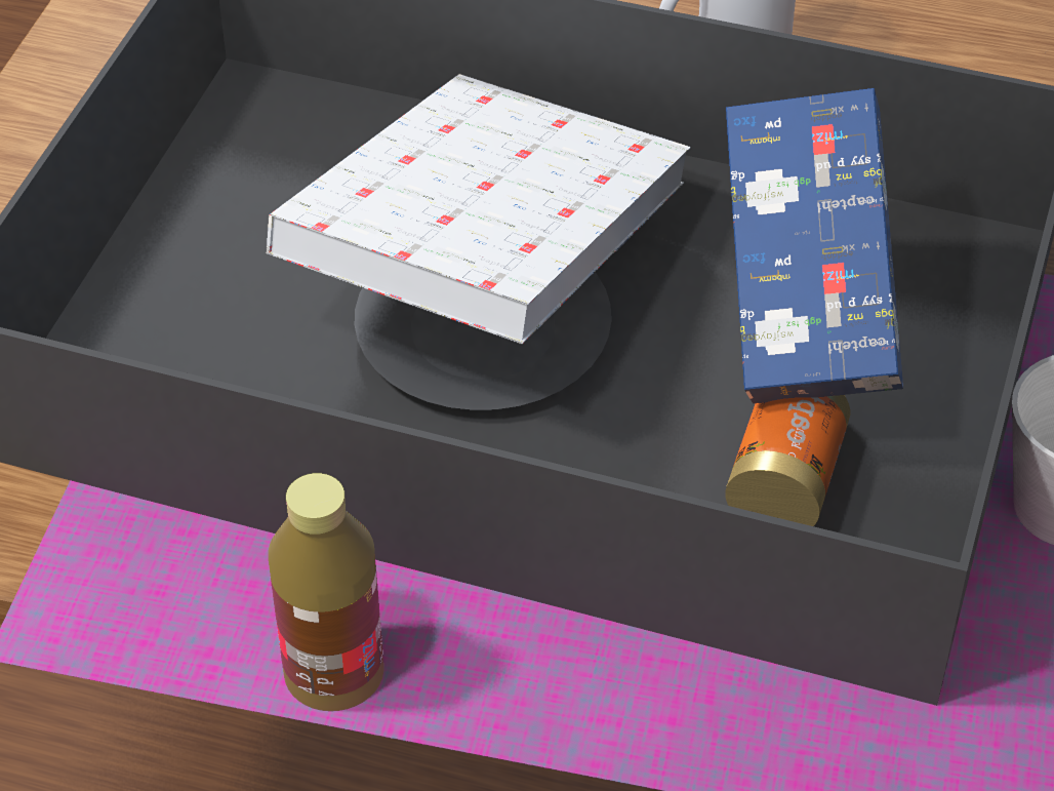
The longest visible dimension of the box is 0.18 meters.
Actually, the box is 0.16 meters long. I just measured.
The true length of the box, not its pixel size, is 0.16 meters.
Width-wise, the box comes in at 0.08 meters.
